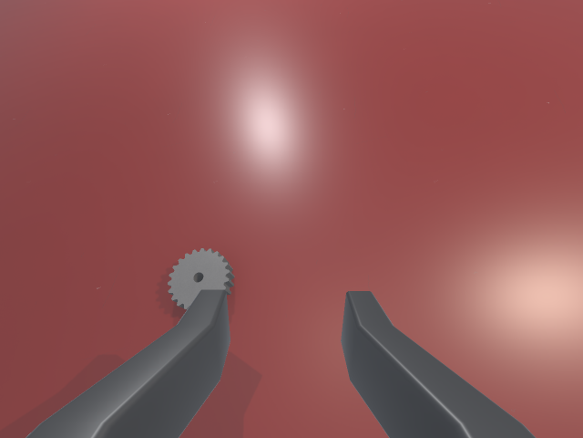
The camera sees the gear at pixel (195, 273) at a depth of 16 centimeters.
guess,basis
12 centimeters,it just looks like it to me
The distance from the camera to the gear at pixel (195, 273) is 16 centimeters.
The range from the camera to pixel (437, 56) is 25 centimeters.
